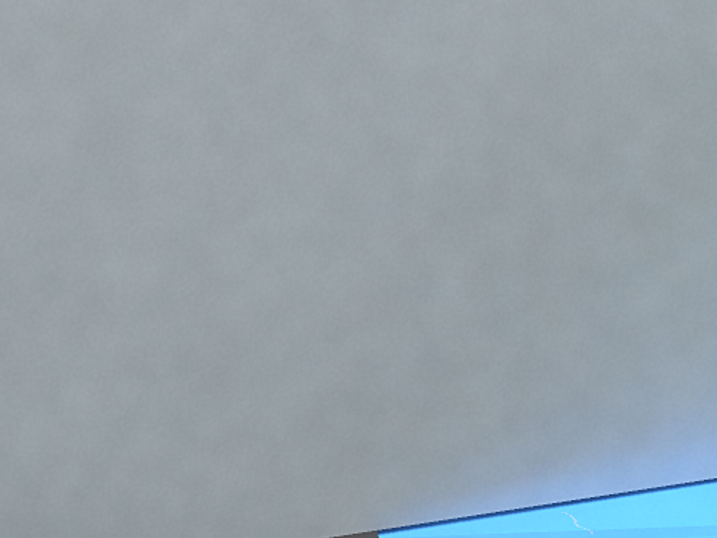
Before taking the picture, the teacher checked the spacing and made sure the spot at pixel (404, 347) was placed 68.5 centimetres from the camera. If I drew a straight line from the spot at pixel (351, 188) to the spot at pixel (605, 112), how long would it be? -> 6.6 centimetres
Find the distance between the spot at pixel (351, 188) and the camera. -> 66 centimetres
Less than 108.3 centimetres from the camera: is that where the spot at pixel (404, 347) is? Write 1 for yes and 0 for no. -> 1
